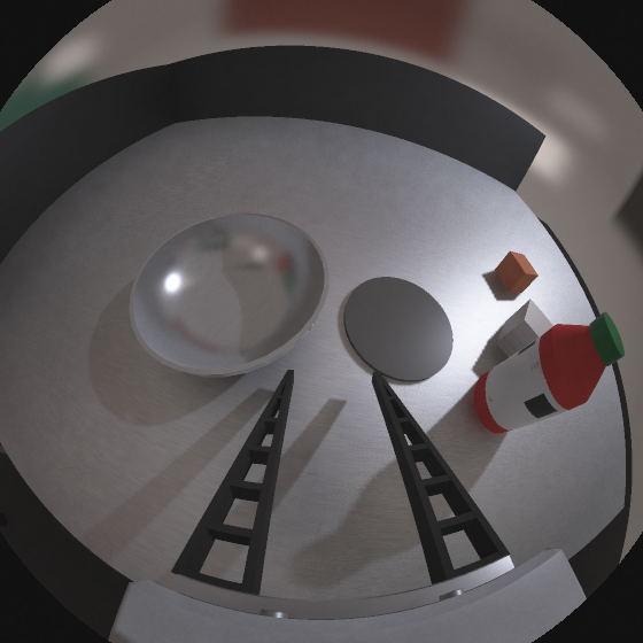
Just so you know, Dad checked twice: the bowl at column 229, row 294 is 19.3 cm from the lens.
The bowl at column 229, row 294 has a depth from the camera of 19.3 cm.
